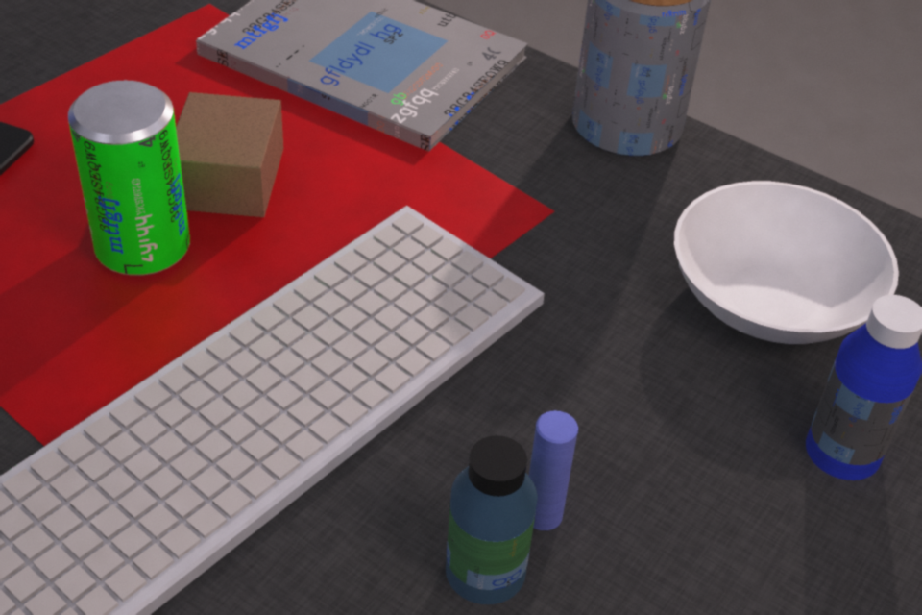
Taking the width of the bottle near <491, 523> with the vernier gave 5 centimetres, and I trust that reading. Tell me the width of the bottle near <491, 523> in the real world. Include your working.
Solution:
Actual size ≈ 5.0 cm (as stated)
Answer: 5.0 cm
